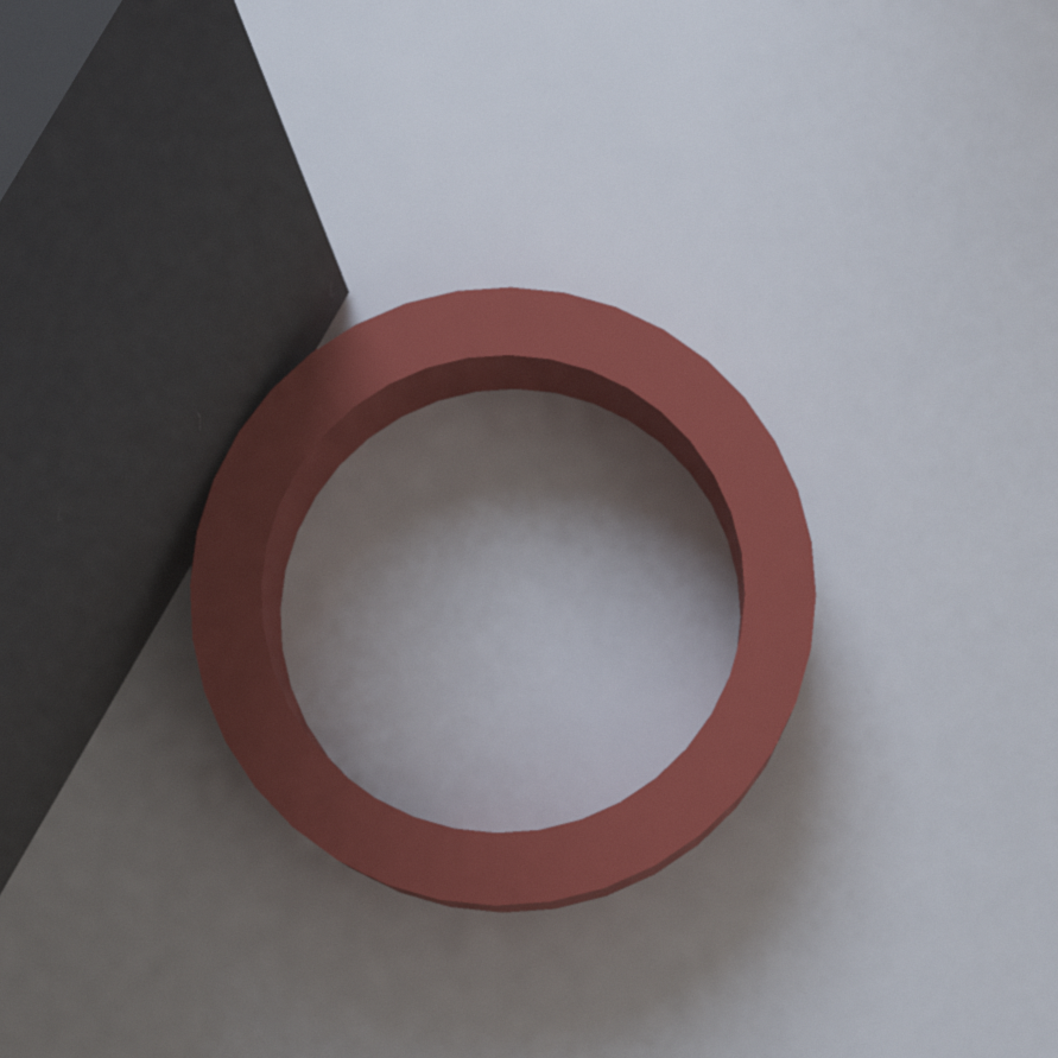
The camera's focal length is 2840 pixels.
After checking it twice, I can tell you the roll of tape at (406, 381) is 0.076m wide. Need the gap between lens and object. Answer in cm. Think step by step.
Real size: about 7.6 cm (as stated)
Opposite edges: (226, 458), (780, 735)
Size in pixels = sqrt((780 - 226)^2 + (735 - 458)^2) = 619 px
Distance from the camera = focal length * real size / size in pixels = 2840 * 7.6 / 619 = 34.9 cm
